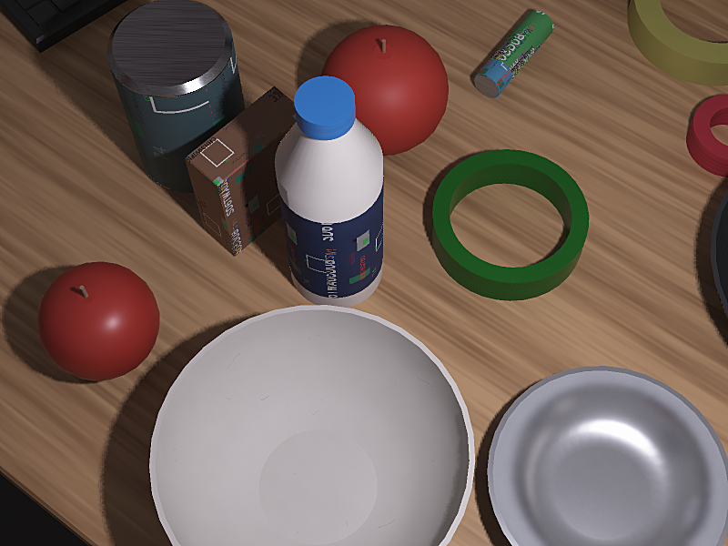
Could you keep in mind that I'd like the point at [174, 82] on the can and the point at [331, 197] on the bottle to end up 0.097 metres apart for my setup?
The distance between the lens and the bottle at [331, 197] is 0.569 metres.
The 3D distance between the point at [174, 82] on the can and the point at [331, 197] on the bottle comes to 0.128 metres.
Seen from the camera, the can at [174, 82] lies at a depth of 0.625 metres.
